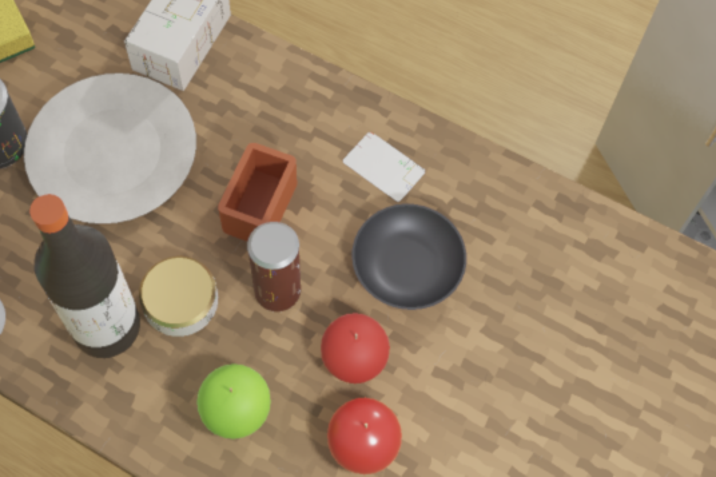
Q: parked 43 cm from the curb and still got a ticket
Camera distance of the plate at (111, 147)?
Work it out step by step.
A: True span ≈ 20.1 cm
Edges: (26, 148), (194, 148)
Apparent span = 194 - 26 = 168 px
Focal length ≈ 1110 px
Distance = focal length * true span / apparent span = 1110 * 20.1 / 168 = 132.8 cm
